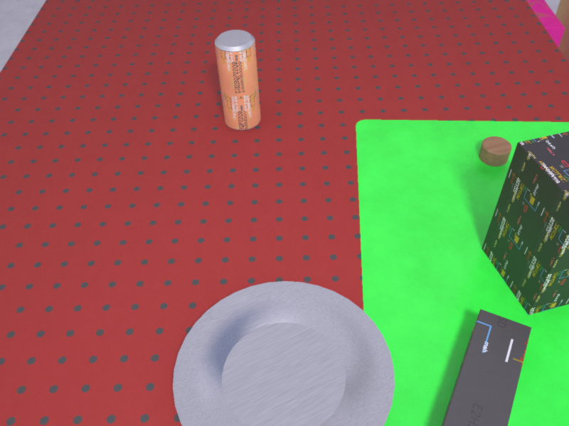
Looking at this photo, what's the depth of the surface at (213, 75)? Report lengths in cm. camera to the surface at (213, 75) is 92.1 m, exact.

Roughly 92.1 cm. The 92.1 m figure must have the wrong number or unit.

